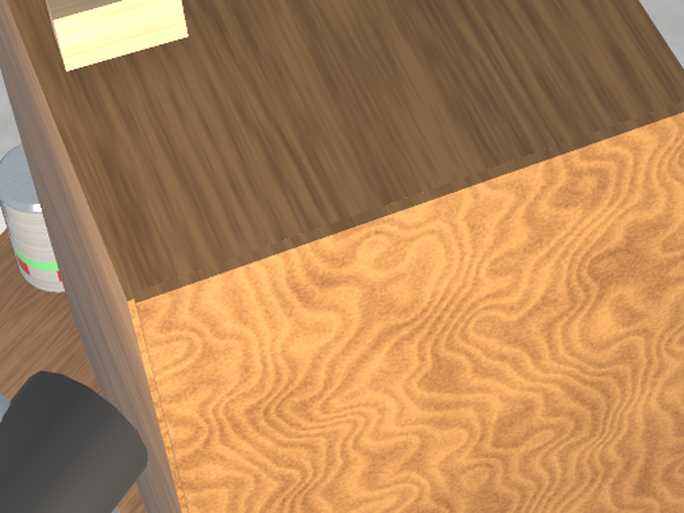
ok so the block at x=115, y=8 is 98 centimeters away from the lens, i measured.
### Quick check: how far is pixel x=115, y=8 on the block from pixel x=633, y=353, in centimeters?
approximately 28.3 centimeters

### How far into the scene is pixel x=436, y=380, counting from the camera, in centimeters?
approximately 103.5 centimeters

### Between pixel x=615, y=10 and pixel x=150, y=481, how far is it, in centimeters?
approximately 37.7 centimeters

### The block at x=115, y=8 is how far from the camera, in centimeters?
98 centimeters

